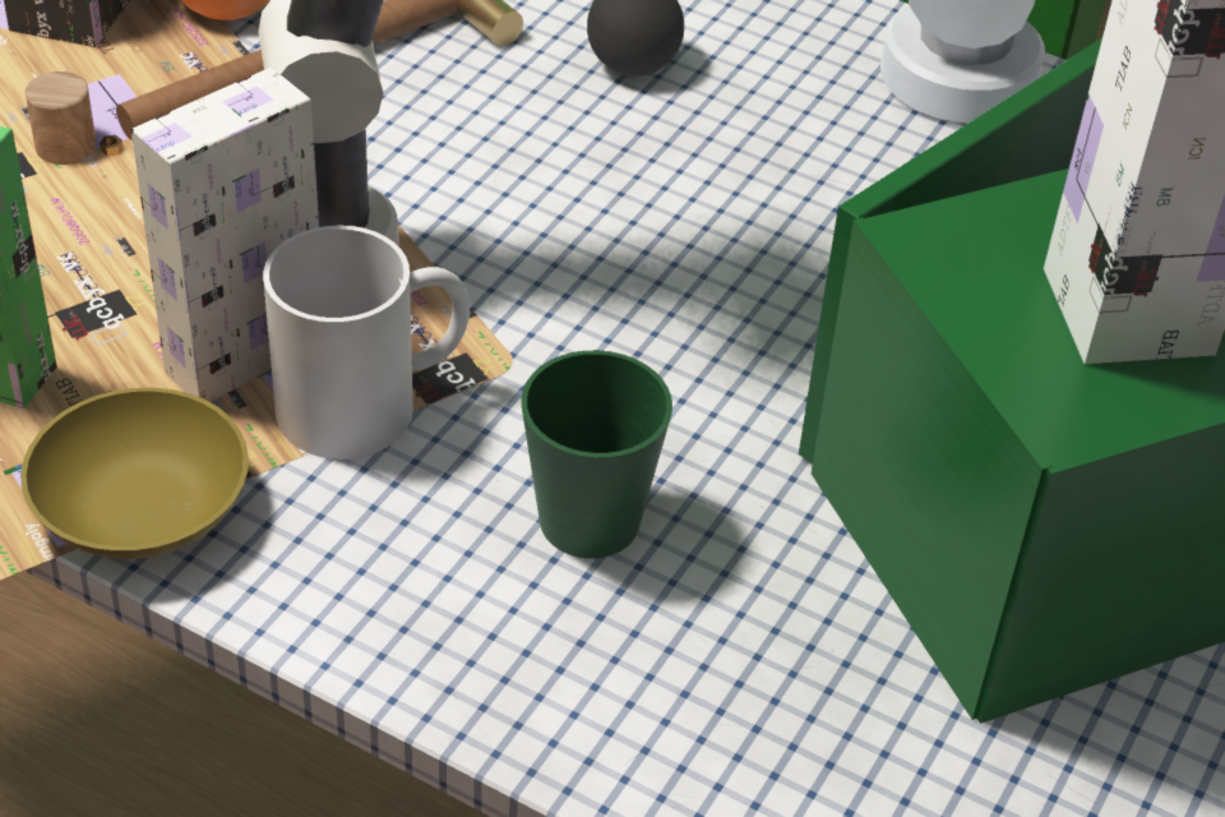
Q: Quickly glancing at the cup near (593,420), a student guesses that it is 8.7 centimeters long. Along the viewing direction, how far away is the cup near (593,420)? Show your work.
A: True size ≈ 11.0 cm
Edge pixels: (556, 546), (611, 351)
Apparent size = √((611 - 556)² + (546 - 351)²) = 203 px
Focal length ≈ 2130 px
Distance from the camera = focal length · true size / apparent size = 2130 · 11.0 / 203 = 115.4 cm
